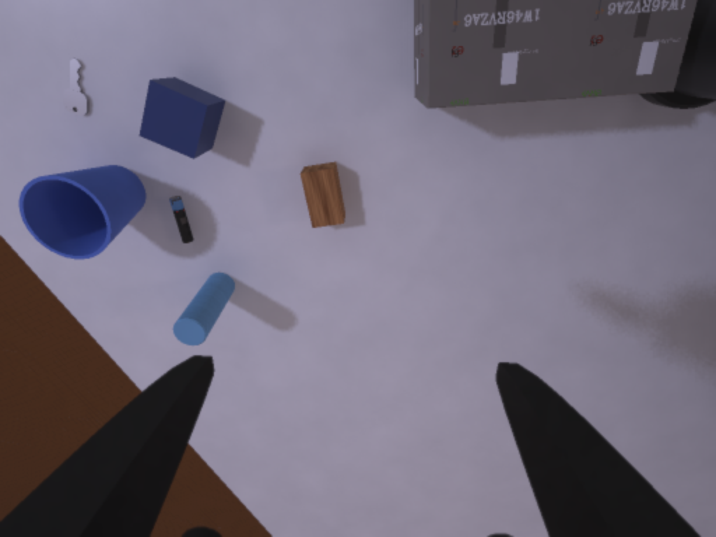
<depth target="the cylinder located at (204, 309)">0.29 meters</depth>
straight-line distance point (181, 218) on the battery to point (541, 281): 0.288 meters.
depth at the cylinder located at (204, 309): 0.29 meters.
